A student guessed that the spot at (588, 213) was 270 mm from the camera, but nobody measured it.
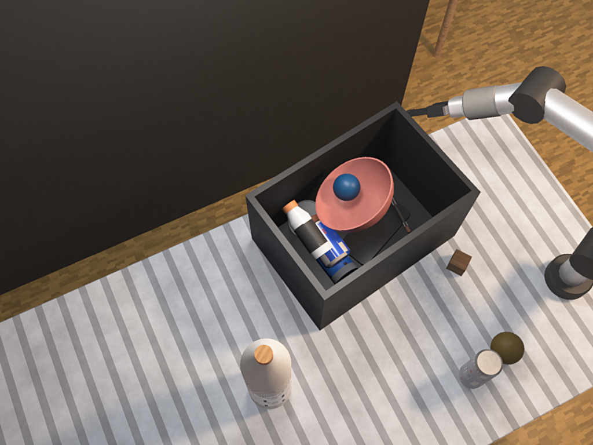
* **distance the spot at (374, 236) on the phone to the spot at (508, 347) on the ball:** 350 mm
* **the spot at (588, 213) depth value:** 2146 mm
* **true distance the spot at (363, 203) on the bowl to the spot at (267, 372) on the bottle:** 426 mm
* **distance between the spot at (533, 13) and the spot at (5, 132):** 2009 mm
